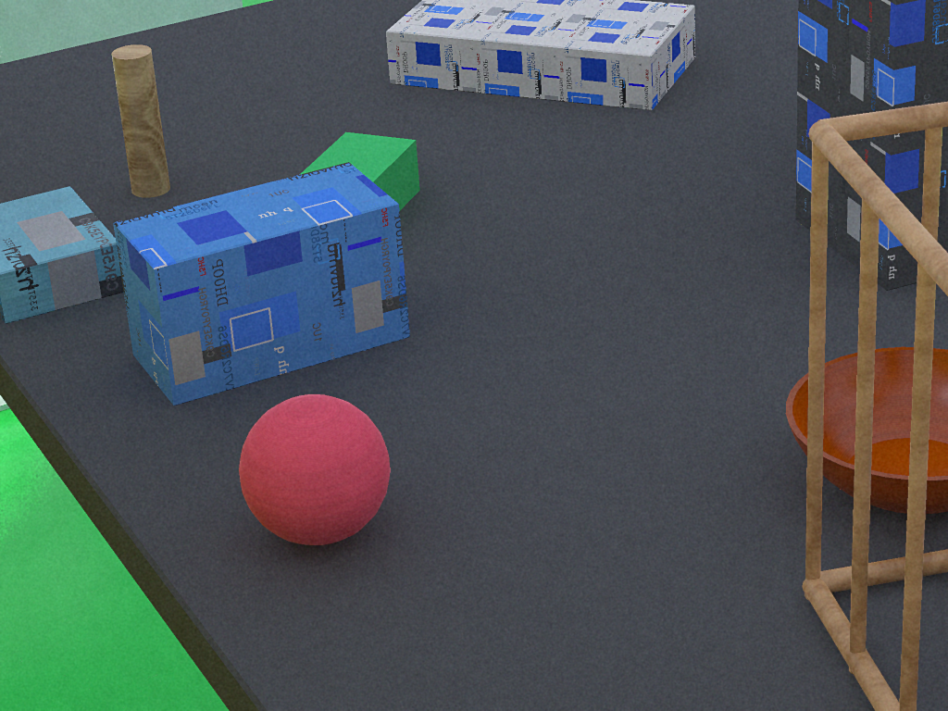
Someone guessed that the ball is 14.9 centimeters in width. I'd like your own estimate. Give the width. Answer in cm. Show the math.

Depth ~ 97.8 cm
Edges: (261, 523), (367, 417)
Apparent size = sqrt((367 - 261)**2 + (523 - 417)**2) = 150 px
Focal length ~ 2240 px
True size = depth * apparent size / focal length = 97.8 * 150 / 2240 = 6.5 cm
